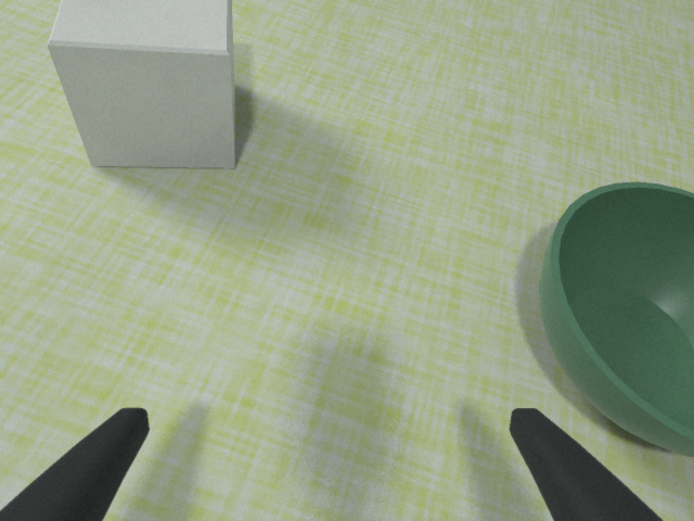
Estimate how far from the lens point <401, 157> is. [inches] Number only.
10.4
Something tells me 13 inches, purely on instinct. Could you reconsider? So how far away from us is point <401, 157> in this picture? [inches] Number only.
10.4
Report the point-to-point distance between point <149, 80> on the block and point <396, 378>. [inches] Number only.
5.8
